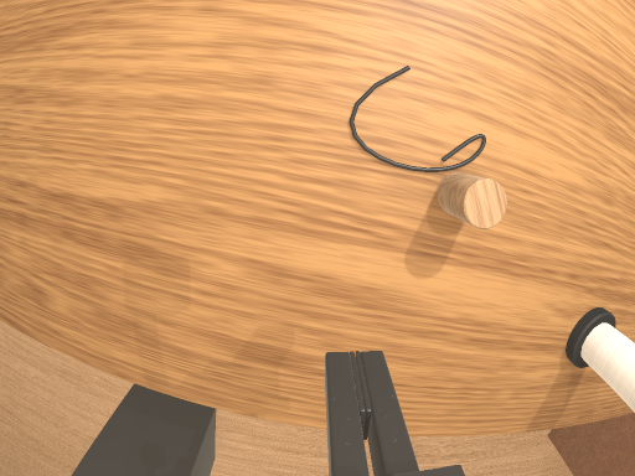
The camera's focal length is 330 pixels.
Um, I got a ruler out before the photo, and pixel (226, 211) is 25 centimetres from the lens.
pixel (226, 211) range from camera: 25 centimetres
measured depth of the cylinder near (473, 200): 19.3 centimetres
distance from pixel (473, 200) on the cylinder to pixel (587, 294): 22.6 centimetres
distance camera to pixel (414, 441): 104.7 centimetres
